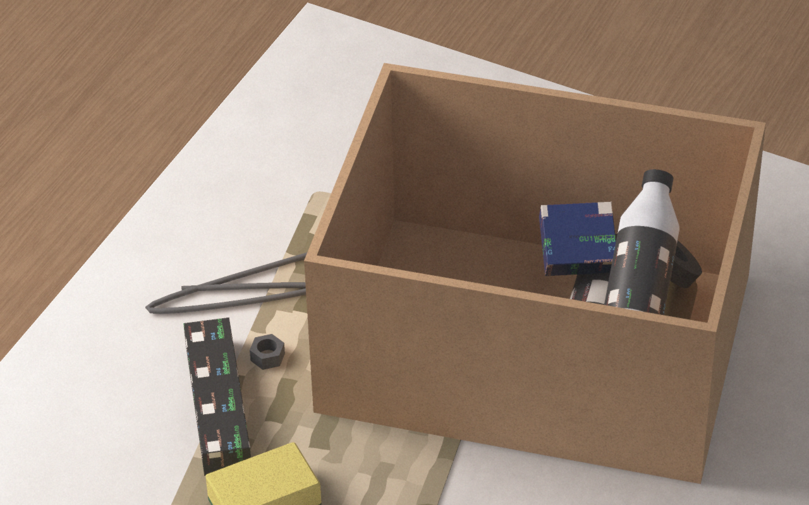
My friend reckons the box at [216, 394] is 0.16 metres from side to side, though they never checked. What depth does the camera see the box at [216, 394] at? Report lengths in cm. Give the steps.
Actual size ≈ 4.8 cm
Opposite edges: (193, 399), (240, 392)
Size in pixels = √((240 - 193)² + (399 - 392)²) = 48 px
Focal length ≈ 2570 px
Depth = focal length · actual size / size in pixels = 2570 · 4.8 / 48 = 257.0 cm
